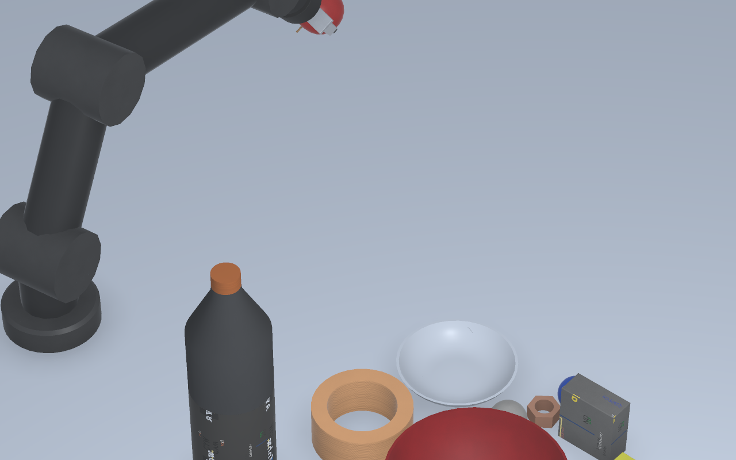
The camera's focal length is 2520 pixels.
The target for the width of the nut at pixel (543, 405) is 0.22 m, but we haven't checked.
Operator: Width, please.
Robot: Around 0.04 m.
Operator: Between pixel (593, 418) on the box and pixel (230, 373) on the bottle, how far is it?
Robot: Around 0.42 m.
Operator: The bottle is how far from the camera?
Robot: Around 2.5 m.
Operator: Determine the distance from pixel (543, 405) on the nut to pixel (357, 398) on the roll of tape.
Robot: Around 0.2 m.
